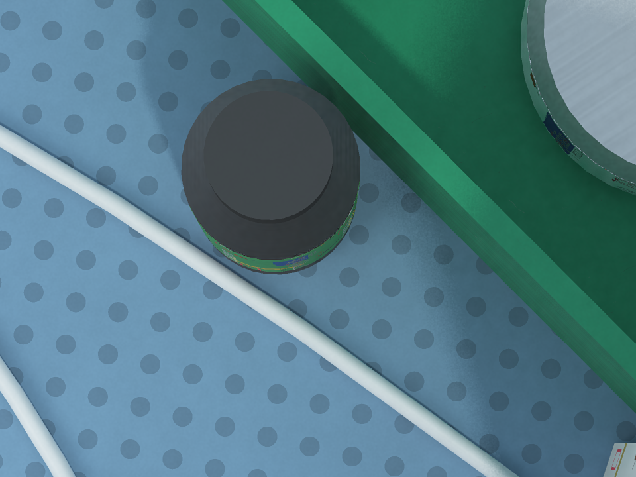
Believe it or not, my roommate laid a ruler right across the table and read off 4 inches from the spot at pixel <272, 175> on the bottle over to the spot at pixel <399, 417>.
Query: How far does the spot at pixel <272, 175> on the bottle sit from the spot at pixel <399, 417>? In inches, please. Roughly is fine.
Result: 4 inches
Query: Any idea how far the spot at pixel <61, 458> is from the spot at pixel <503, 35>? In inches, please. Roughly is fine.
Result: ~5 inches
